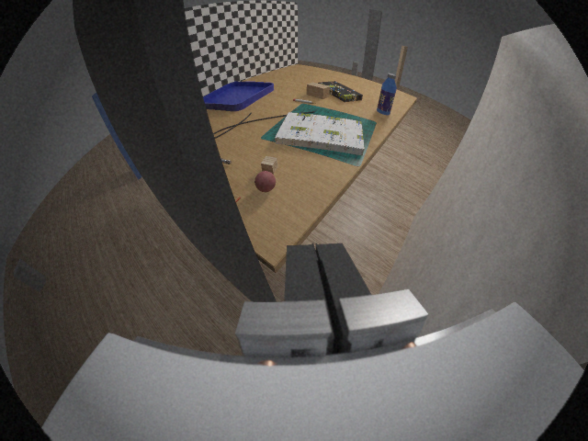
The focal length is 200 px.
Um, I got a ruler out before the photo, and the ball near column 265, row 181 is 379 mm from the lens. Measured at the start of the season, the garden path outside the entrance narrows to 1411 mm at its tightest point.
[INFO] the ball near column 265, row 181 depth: 379 mm
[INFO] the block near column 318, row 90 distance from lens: 679 mm
